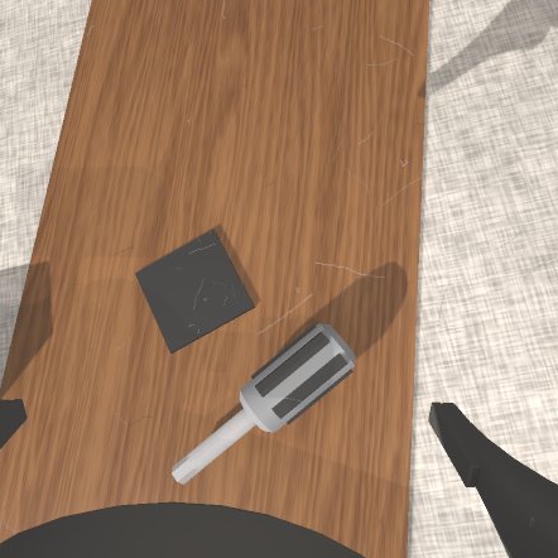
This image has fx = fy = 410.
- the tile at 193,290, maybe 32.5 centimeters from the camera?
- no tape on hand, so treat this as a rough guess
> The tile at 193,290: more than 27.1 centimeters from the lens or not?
No.
